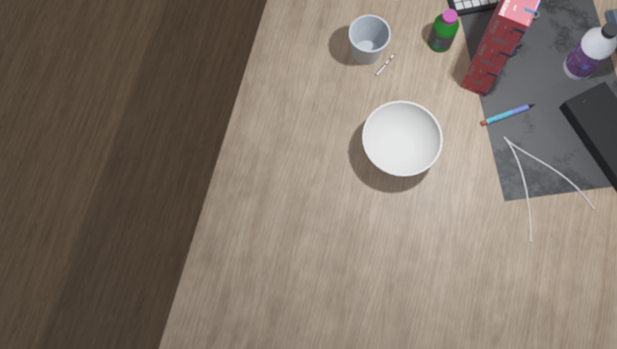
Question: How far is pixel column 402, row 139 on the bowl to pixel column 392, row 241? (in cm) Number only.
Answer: 21.9

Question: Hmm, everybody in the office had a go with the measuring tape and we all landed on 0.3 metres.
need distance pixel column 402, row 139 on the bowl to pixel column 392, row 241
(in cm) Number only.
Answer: 30

